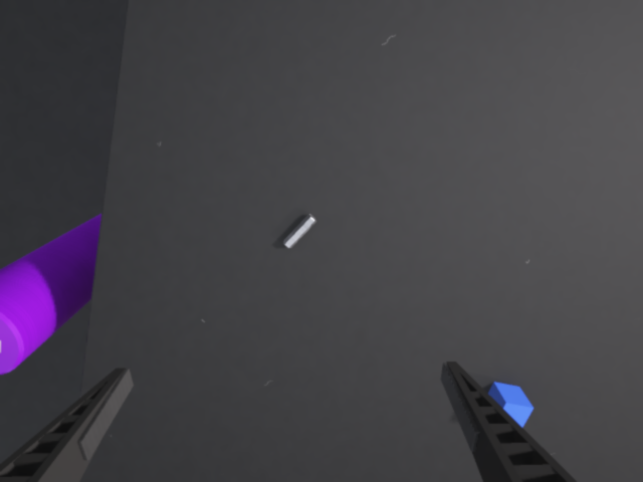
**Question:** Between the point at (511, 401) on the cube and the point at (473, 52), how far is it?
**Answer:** ~332 mm.

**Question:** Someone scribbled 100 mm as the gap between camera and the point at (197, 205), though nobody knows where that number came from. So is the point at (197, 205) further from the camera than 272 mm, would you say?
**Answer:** Yes.

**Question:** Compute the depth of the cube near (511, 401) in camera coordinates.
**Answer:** ~387 mm.

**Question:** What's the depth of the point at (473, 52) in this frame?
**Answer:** ~292 mm.

